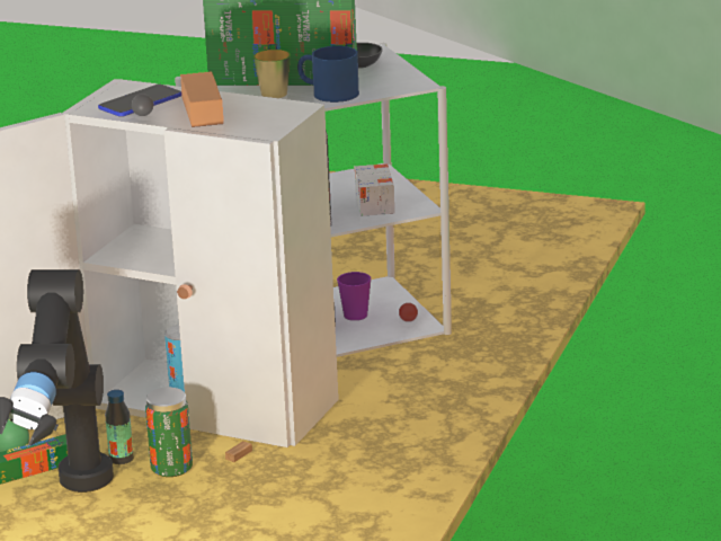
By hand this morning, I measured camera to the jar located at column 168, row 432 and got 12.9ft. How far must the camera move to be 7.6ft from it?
5.3ft

